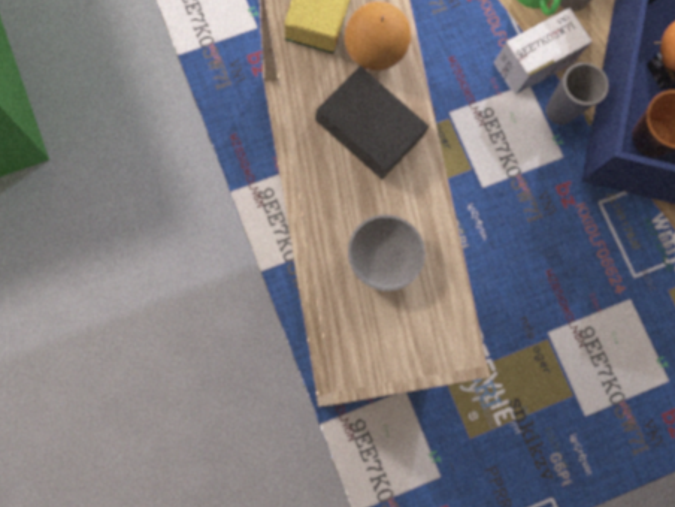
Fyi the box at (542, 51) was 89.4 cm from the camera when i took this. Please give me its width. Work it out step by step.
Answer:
Distance ≈ 89.4 cm, as given
Edge pixels: (530, 28), (554, 72)
Size in the image = √((554 − 530)² + (72 − 28)²) = 50 px
Focal length ≈ 760 px
Physical size = distance × size in the image / focal length = 89.4 × 50 / 760 = 5.9 cm
